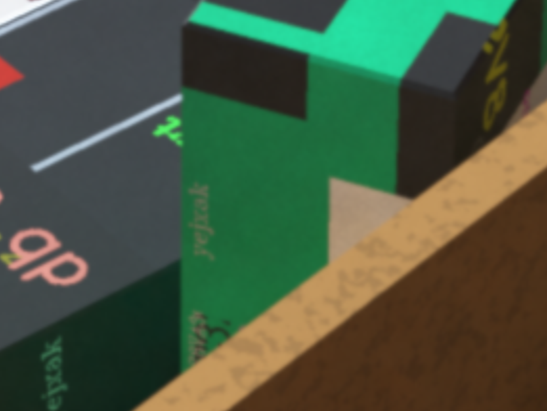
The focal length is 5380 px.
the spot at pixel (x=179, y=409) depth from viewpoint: 69 cm
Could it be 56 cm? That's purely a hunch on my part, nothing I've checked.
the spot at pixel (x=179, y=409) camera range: 69 cm
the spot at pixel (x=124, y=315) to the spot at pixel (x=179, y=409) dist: 18 cm
